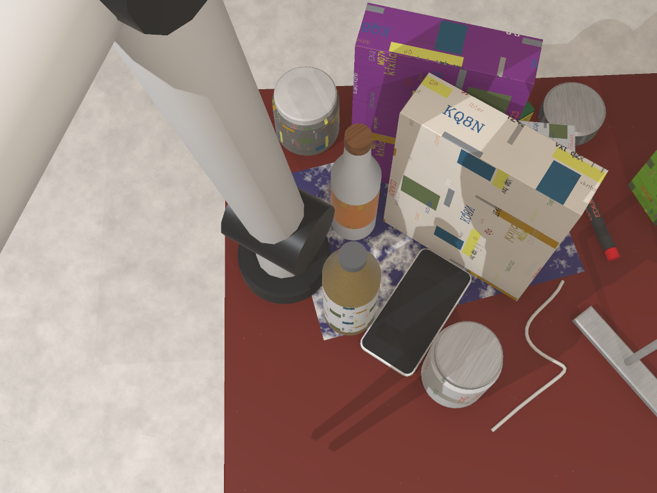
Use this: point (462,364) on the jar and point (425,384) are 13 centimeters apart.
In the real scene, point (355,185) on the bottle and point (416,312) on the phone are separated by 25 centimeters, point to point.
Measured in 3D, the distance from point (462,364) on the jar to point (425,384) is 13 centimeters.
